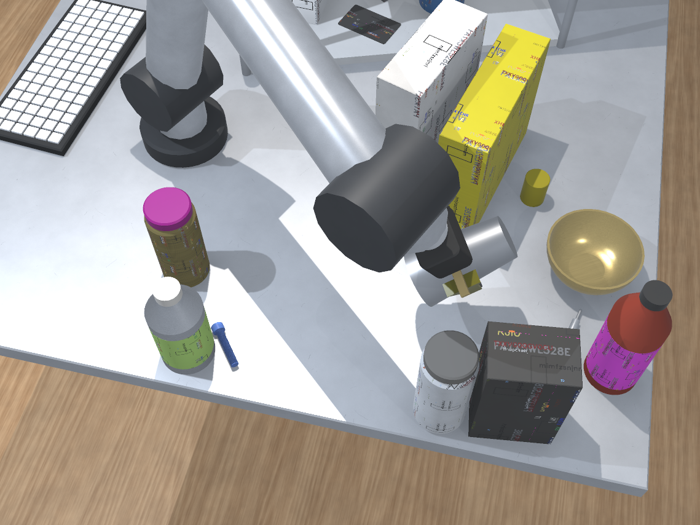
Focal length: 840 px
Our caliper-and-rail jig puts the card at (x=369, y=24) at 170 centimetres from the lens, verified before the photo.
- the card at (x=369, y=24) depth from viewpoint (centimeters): 170
